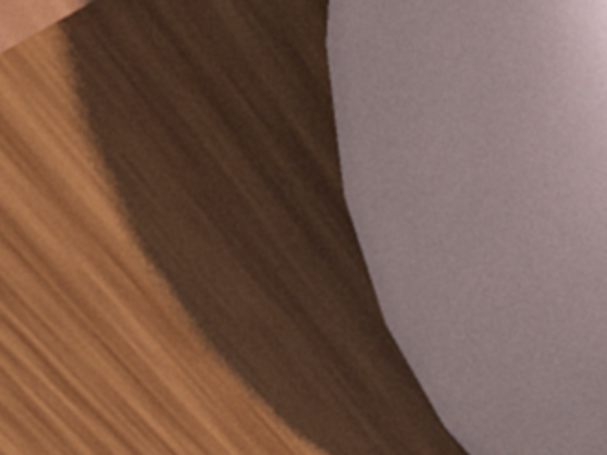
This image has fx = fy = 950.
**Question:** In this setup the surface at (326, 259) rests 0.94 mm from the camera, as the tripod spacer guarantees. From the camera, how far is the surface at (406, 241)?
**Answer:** 143 mm

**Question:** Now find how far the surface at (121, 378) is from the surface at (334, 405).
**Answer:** 40 mm

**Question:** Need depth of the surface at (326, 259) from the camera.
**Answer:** About 166 mm, going by the photo. Is 0.94 mm a typo?

